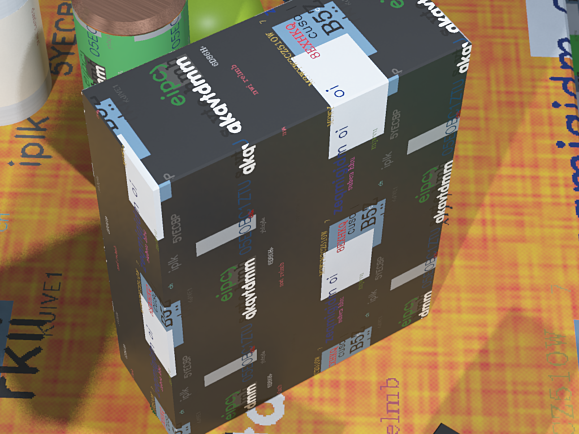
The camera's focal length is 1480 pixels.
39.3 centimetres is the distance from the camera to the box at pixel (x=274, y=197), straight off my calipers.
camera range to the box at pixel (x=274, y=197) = 39.3 centimetres
